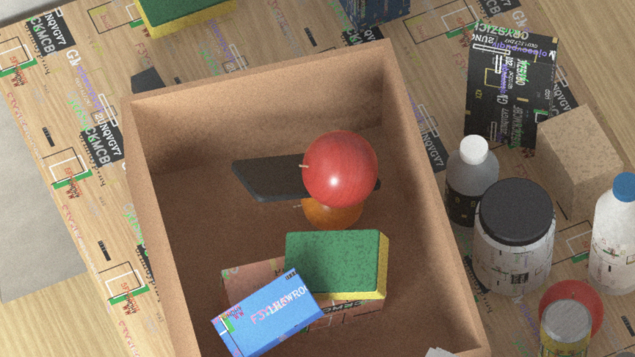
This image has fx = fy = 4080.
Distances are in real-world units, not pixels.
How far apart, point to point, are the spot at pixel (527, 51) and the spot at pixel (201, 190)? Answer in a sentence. From the spot at pixel (527, 51) to the spot at pixel (201, 190) it is 40 cm.
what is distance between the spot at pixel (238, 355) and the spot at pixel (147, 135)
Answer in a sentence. The Euclidean distance from the spot at pixel (238, 355) to the spot at pixel (147, 135) measures 32 cm.
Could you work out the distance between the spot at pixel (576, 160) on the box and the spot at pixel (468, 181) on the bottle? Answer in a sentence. The distance from the spot at pixel (576, 160) on the box to the spot at pixel (468, 181) on the bottle is 13 cm.
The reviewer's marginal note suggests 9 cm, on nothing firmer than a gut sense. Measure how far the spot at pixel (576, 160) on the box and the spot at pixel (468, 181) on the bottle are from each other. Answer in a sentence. Measured point to point, the spot at pixel (576, 160) on the box and the spot at pixel (468, 181) on the bottle are 13 cm apart.
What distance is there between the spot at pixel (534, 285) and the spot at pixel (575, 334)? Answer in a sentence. Going straight from the spot at pixel (534, 285) to the spot at pixel (575, 334) covers 17 cm.
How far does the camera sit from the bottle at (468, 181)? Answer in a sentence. The bottle at (468, 181) has a depth from the camera of 440 cm.
